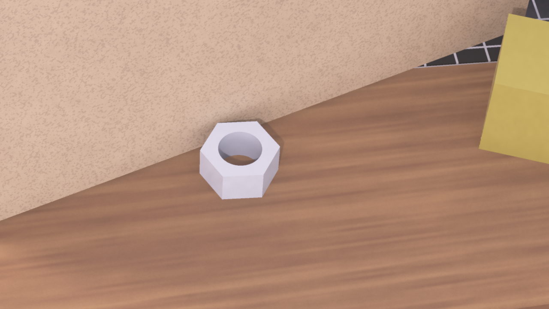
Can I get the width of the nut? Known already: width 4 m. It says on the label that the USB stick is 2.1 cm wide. 4 m can't be right. It looks like about 4 cm.
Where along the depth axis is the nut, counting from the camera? 70 cm
